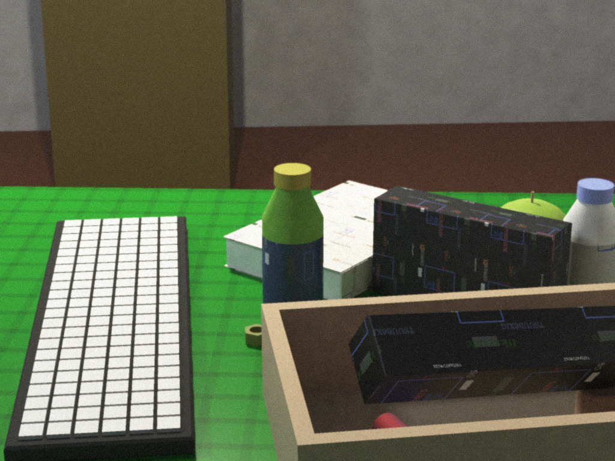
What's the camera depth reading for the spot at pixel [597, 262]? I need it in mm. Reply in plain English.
Looks like 1047 millimetres.

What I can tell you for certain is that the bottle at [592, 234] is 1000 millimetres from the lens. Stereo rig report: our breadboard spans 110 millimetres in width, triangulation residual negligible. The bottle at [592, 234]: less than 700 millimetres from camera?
nope

